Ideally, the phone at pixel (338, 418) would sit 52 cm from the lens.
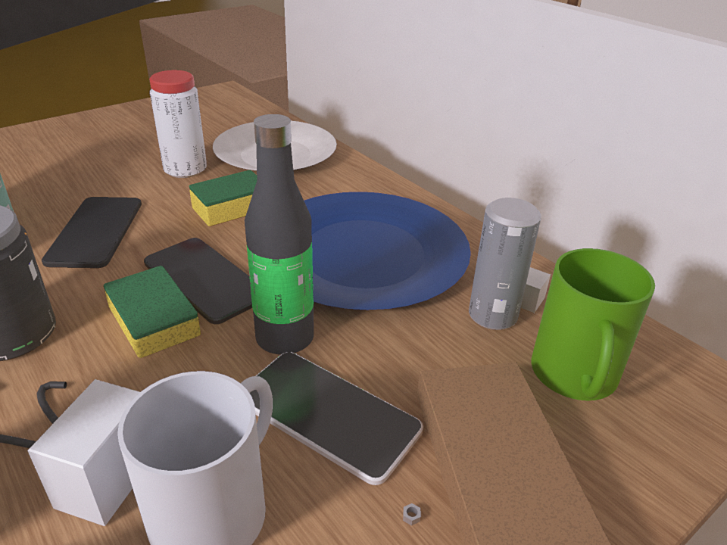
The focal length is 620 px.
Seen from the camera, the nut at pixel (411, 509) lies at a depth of 47.5 cm.
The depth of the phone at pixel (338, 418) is 54 cm.
